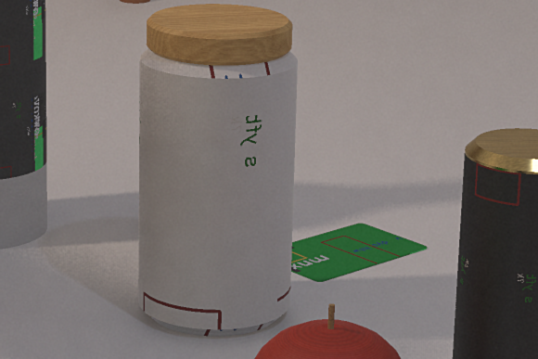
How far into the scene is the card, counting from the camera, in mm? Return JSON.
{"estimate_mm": 1003}
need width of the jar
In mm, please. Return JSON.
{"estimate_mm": 75}
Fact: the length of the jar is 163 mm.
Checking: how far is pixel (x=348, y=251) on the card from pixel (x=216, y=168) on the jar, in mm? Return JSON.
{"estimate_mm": 171}
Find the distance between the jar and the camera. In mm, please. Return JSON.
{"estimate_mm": 855}
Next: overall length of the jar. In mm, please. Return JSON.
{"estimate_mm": 163}
